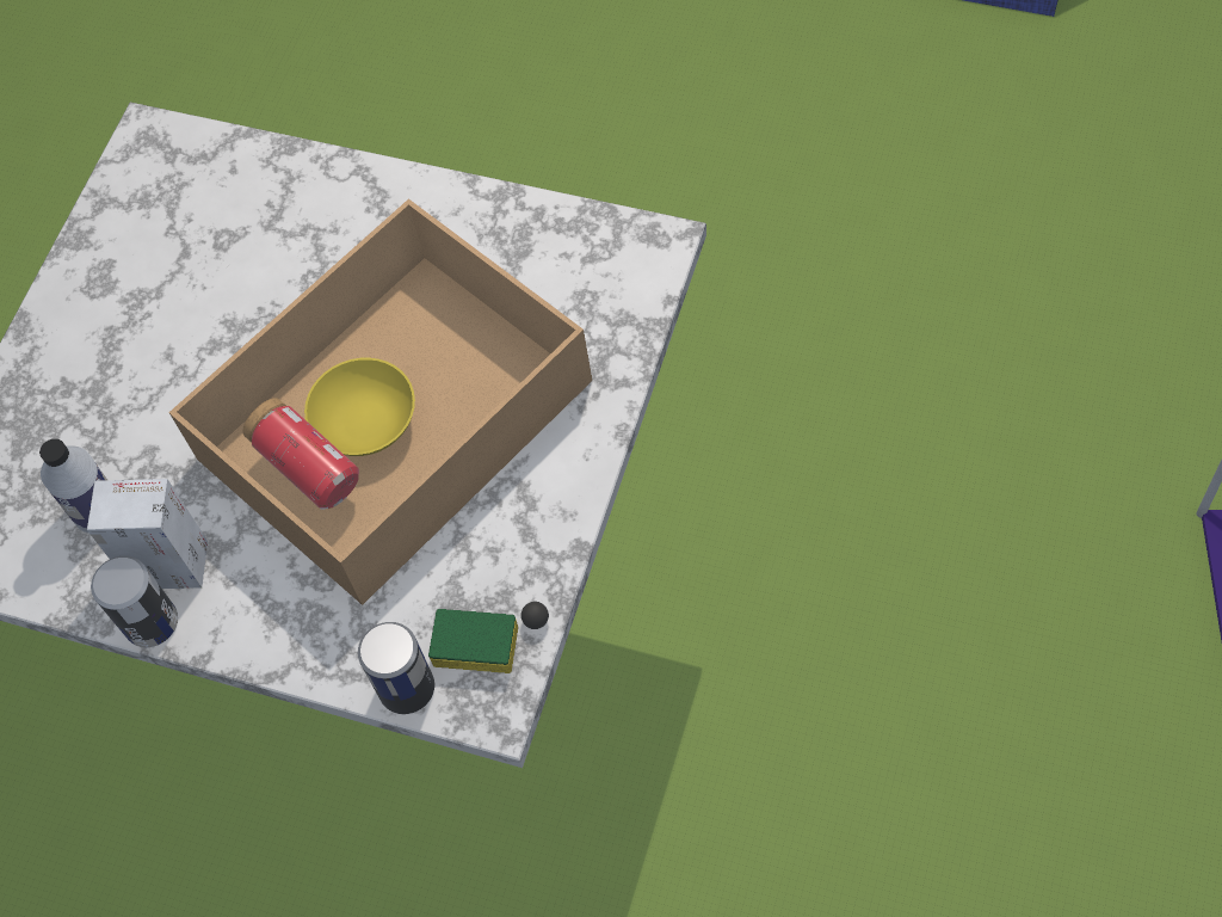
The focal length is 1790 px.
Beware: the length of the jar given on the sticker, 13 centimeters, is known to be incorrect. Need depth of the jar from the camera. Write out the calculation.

Physical size: about 15.0 cm
Endpoints: (254, 410), (346, 495)
Apparent size = sqrt((346 - 254)^2 + (495 - 410)^2) = 125 px
Distance = focal length * physical size / apparent size = 1790 * 15.0 / 125 = 214.8 cm
